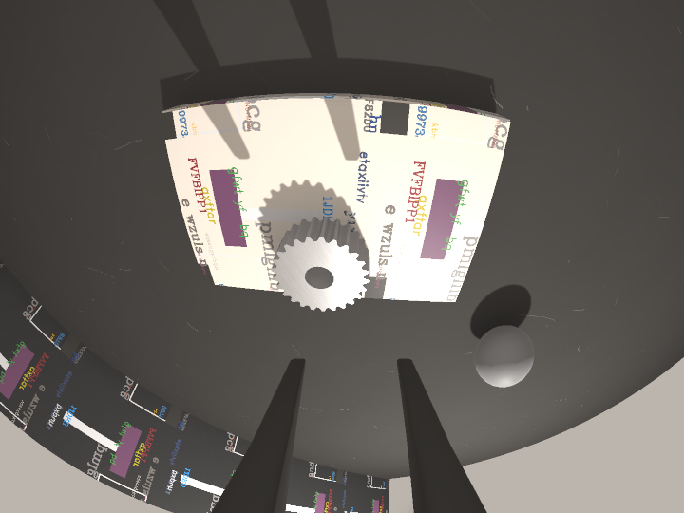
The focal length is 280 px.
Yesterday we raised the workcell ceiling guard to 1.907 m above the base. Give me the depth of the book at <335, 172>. 0.14 m
